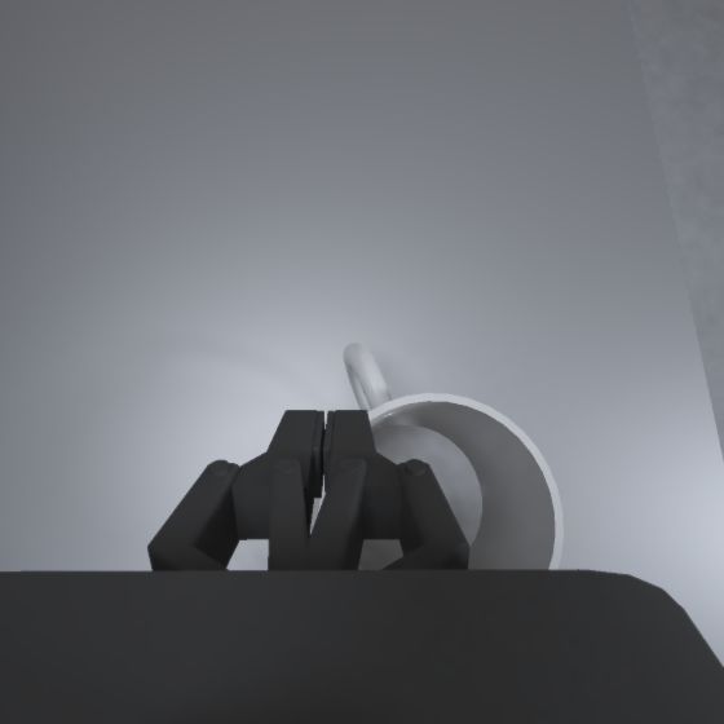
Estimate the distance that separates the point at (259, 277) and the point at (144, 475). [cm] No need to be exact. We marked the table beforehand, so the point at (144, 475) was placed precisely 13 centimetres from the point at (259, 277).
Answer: 13 centimetres
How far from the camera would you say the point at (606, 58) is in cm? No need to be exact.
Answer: 34 centimetres
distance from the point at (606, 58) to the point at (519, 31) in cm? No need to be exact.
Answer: 6 centimetres
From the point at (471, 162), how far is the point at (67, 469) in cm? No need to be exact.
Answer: 30 centimetres
